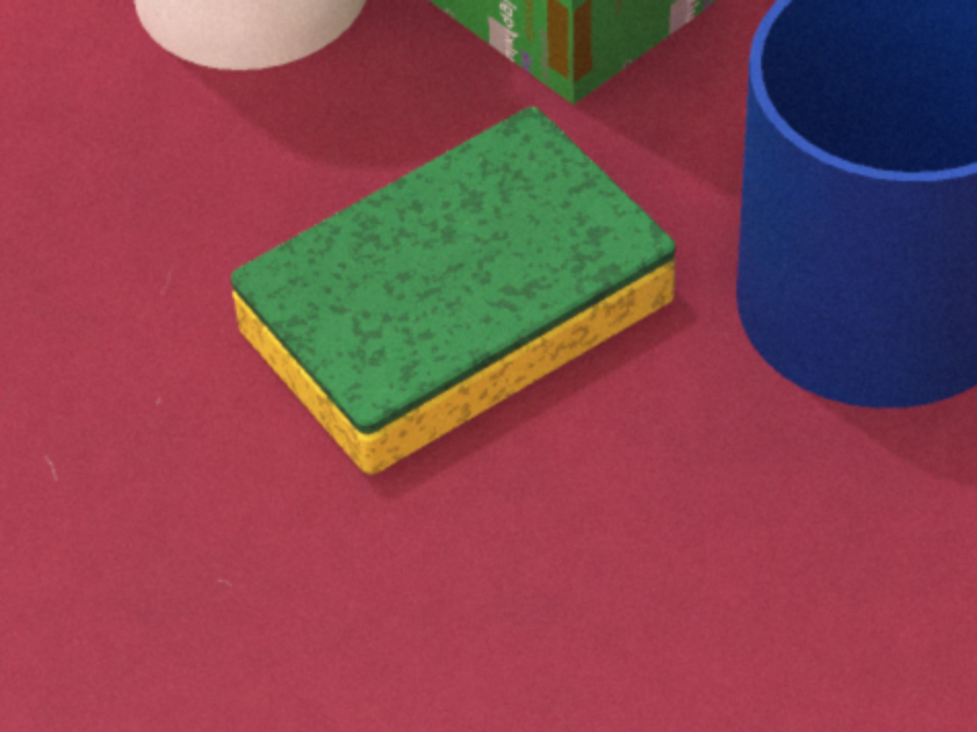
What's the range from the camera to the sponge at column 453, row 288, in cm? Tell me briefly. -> Roughly 81 centimeters from the viewpoint.
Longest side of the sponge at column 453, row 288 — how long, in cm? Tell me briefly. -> close to 11.1 centimeters
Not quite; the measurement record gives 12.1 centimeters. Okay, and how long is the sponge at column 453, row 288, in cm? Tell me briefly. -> 12.1 centimeters, going by the figure you gave.
